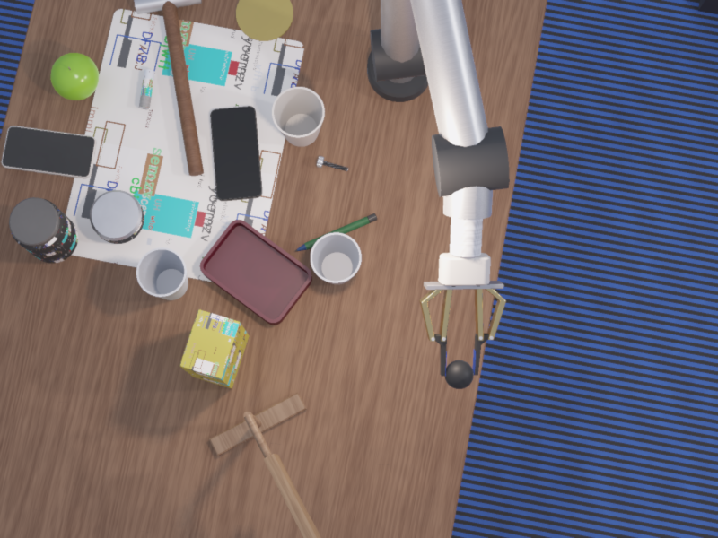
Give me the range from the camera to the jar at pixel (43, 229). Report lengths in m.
Roughly 2.06 m from the viewpoint.
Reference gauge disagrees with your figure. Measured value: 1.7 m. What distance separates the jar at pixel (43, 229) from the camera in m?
Depth: 1.7 m.
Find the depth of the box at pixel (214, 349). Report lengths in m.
Depth: 1.65 m.
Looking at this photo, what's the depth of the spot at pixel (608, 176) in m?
2.54 m from the camera.
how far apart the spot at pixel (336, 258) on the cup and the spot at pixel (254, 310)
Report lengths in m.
I get 0.13 m.
